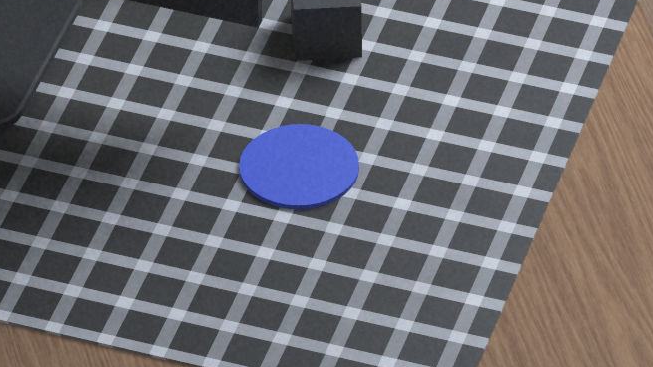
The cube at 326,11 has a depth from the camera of 3.73 m.
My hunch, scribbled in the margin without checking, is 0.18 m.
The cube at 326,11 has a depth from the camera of 3.73 m.
